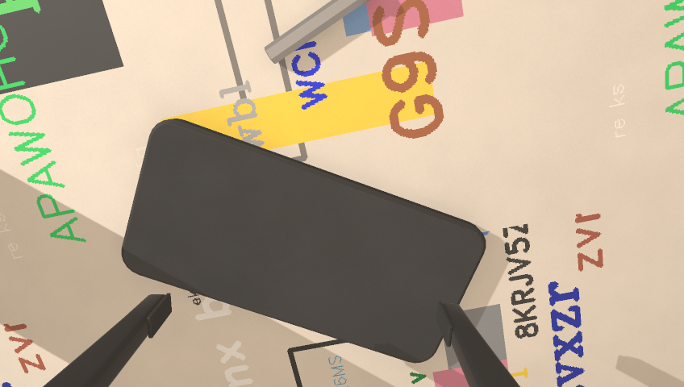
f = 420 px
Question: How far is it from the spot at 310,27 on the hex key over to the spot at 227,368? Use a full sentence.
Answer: As the crow flies, the spot at 310,27 on the hex key to the spot at 227,368 is 16.4 centimetres.

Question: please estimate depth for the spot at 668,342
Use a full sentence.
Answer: The spot at 668,342 is at a depth of 20.3 centimetres.

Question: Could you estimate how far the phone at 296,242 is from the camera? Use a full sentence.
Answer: Seen from the camera, the phone at 296,242 lies at a depth of 18.2 centimetres.

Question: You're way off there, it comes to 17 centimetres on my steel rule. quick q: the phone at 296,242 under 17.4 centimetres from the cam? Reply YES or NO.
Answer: YES

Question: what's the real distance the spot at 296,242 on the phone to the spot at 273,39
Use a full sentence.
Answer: Taking depth into account, the spot at 296,242 on the phone and the spot at 273,39 are 7.9 centimetres apart.

